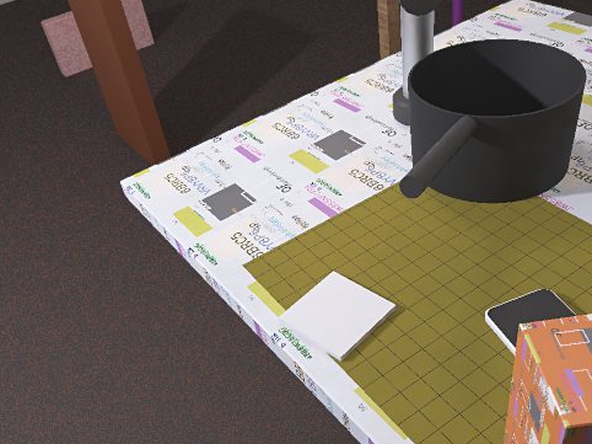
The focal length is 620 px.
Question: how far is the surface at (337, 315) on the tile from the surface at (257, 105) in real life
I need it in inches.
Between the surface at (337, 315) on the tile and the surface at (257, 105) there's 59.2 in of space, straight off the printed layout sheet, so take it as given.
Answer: 59.2

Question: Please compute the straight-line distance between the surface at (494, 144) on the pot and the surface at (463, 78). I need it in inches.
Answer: 5.5

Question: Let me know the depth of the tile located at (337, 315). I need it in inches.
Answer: 17.8

